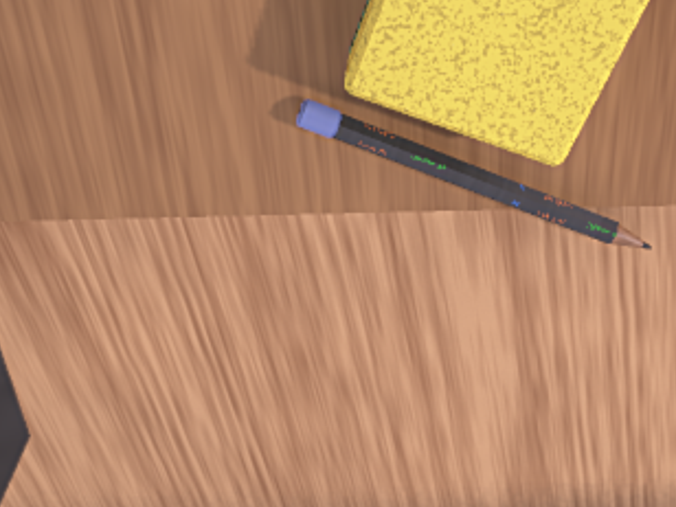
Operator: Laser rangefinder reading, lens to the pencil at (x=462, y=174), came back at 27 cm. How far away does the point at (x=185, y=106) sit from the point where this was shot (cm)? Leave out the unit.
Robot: 27
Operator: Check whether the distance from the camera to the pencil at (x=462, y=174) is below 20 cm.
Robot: no
